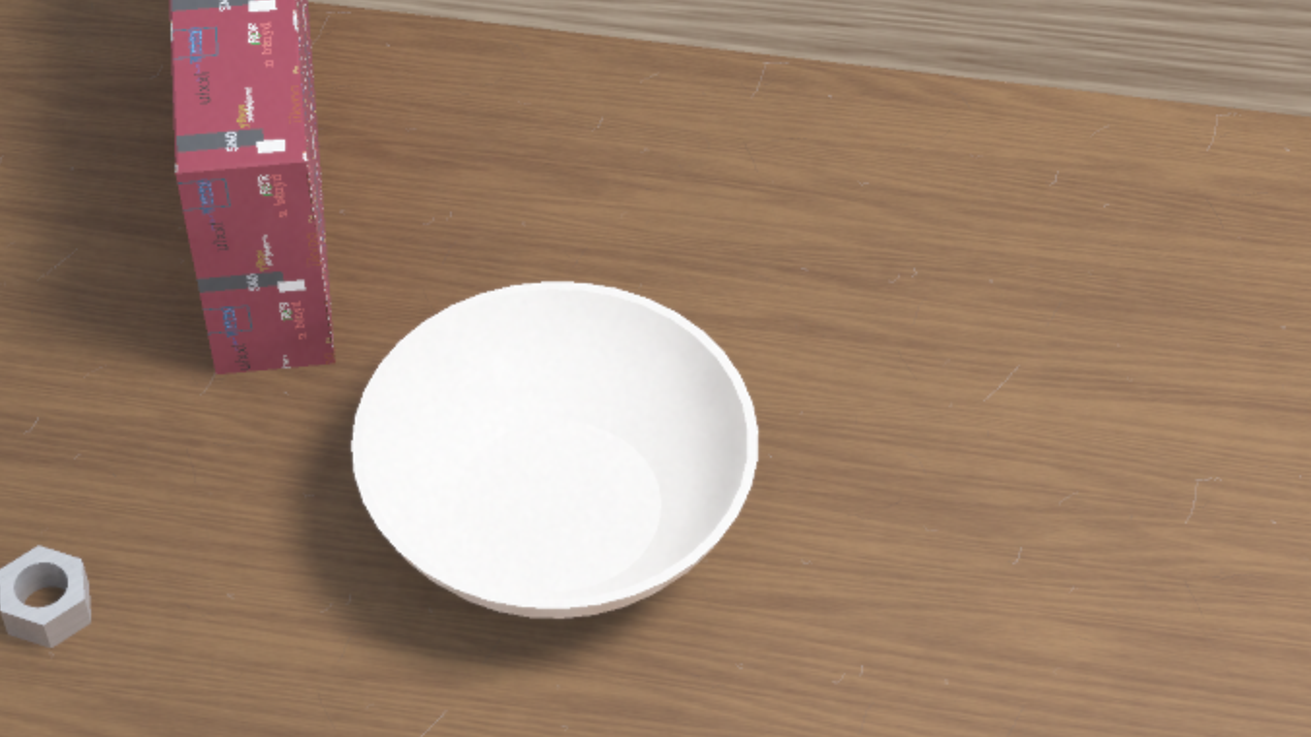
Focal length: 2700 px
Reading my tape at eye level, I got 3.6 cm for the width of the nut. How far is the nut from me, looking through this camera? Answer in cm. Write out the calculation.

Actual size = 3.6 cm (as stated)
Edge pixels: (1, 600), (88, 592)
Size in the image = √((88 - 1)² + (600 - 592)²) = 87 px
Distance = focal length × actual size / size in the image = 2700 × 3.6 / 87 = 111.7 cm
